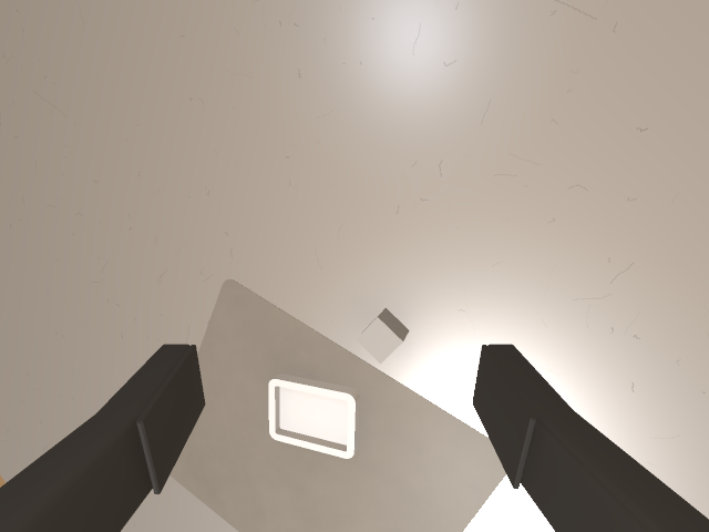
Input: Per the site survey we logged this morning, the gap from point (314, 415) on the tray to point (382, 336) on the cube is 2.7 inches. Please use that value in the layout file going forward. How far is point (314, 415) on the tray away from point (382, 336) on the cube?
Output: 2.7 inches
